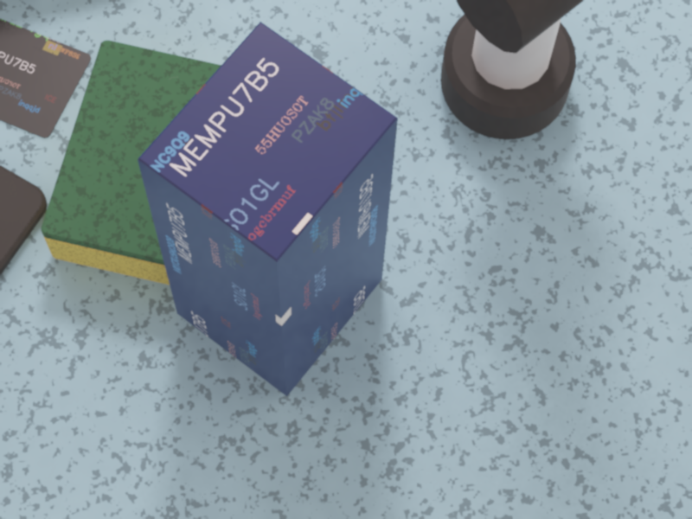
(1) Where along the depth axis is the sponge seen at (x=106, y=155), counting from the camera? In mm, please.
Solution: The sponge seen at (x=106, y=155) sits 855 mm from the camera.
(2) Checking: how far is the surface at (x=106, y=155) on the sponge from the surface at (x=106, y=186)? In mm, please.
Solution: Taking depth into account, the surface at (x=106, y=155) on the sponge and the surface at (x=106, y=186) are 17 mm apart.
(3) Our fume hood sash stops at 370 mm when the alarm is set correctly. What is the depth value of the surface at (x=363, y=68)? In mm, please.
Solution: The z-distance from the camera to the surface at (x=363, y=68) is 914 mm.
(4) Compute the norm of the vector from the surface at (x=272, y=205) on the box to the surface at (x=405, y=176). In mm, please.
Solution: The Euclidean distance from the surface at (x=272, y=205) on the box to the surface at (x=405, y=176) measures 229 mm.
